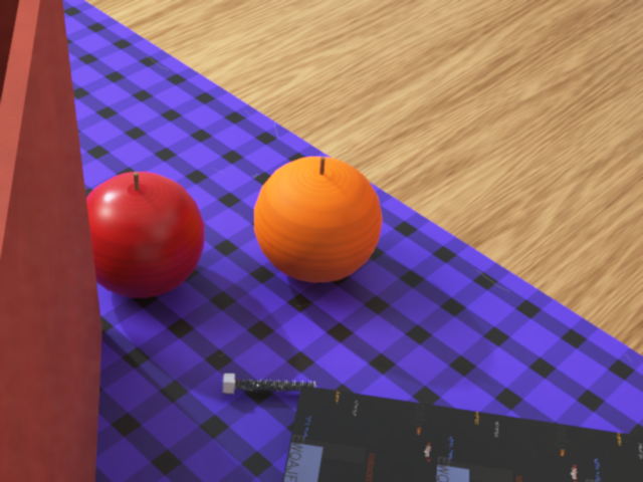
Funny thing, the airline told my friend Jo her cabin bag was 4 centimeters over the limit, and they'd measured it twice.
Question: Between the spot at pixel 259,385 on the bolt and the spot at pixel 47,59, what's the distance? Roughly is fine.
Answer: 21 centimeters

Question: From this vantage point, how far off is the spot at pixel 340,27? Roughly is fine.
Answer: 223 centimeters

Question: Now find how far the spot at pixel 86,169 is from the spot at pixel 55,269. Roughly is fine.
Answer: 28 centimeters

